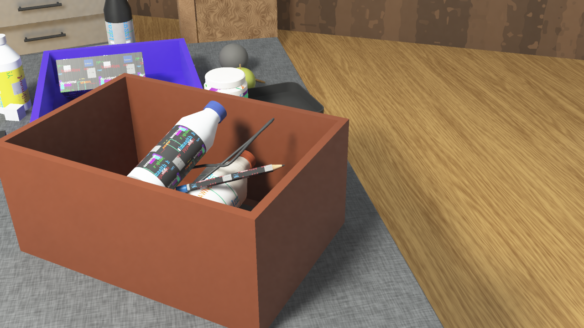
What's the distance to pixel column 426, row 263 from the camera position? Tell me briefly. 2058 mm, roughly.
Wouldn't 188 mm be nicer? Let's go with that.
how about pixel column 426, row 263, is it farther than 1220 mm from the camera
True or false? True
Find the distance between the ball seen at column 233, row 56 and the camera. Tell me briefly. 1394 mm.
